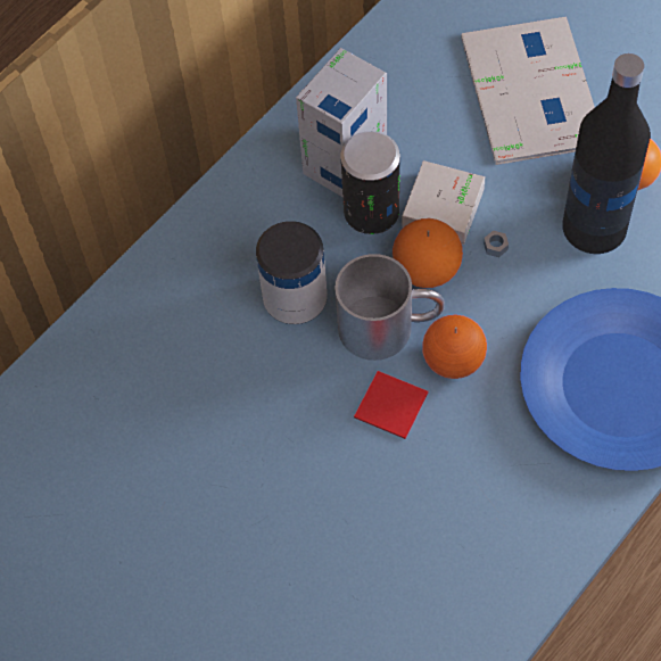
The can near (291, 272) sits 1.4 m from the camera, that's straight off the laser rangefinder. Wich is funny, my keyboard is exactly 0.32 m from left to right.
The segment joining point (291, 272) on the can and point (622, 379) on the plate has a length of 0.33 m.
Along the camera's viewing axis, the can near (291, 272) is 1.4 m out.
